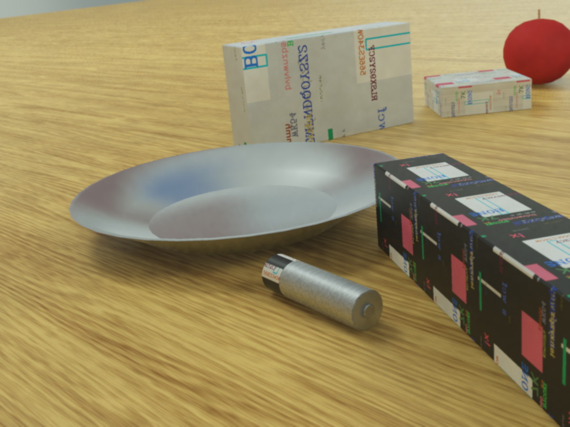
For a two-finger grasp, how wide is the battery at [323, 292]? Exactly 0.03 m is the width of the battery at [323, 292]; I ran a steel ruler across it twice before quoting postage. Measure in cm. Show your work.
Real span ≈ 3.0 cm (from the question)
Answer: 3.0 cm
